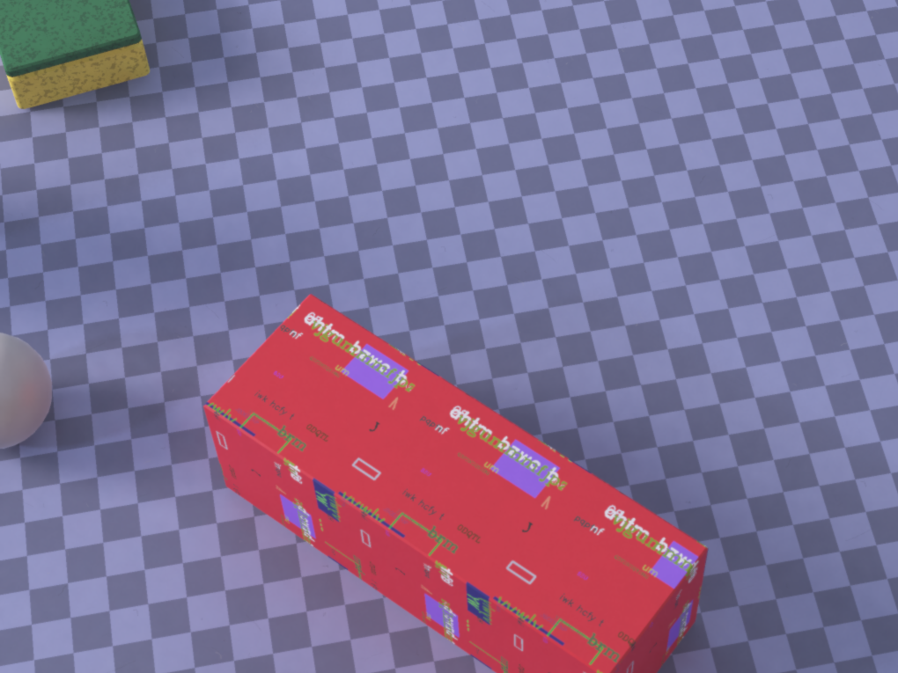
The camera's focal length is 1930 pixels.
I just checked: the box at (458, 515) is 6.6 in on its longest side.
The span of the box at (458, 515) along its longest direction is 6.6 in.
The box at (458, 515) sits 23.7 in from the camera.
